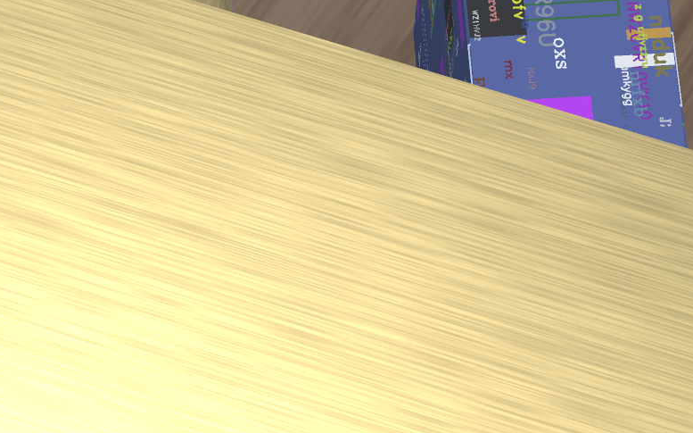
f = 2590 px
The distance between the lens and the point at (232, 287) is 0.392 meters.
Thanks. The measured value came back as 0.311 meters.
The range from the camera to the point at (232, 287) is 0.311 meters.
